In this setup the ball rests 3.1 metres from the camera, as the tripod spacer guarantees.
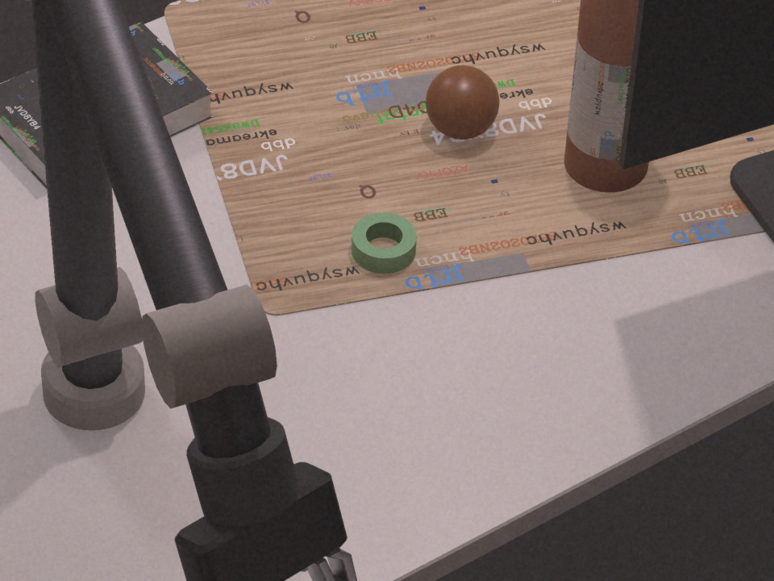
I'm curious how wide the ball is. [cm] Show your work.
Depth ≈ 310.0 cm (your figure)
Edges: (426, 102), (499, 102)
Span in pixels = 499 - 426 = 73 px
Focal length ≈ 2840 px
Physical span = depth * span in pixels / focal length = 310.0 * 73 / 2840 = 8.0 cm
